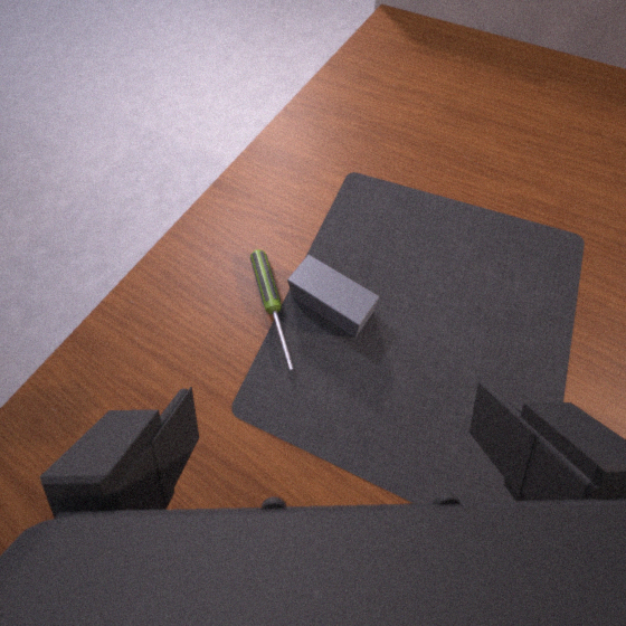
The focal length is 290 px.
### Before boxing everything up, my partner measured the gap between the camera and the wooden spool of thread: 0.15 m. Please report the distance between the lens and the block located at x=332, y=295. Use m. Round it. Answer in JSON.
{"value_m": 0.26}

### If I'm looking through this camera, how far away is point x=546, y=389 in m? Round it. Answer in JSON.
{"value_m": 0.26}

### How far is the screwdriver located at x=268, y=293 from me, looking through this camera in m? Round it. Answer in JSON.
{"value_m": 0.29}

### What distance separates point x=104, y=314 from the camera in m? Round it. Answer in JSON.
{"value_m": 0.31}

